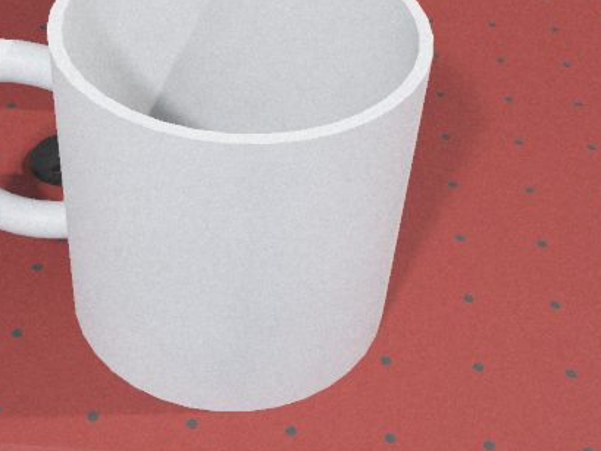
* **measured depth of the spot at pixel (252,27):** 26.9 centimetres
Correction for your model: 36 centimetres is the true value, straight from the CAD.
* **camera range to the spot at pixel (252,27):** 36 centimetres
